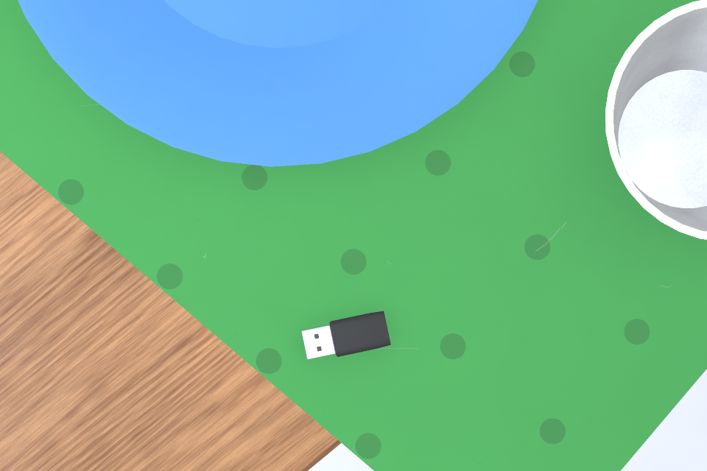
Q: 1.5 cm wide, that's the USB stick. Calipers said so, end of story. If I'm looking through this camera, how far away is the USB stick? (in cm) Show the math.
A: Actual span ≈ 1.5 cm (from the question)
Endpoints: (342, 318), (349, 354)
Span in the image = √((349 − 342)² + (354 − 318)²) = 37 px
Focal length ≈ 2000 px
Depth = focal length × actual span ÷ span in the image = 2000 × 1.5 ÷ 37 = 81.1 cm
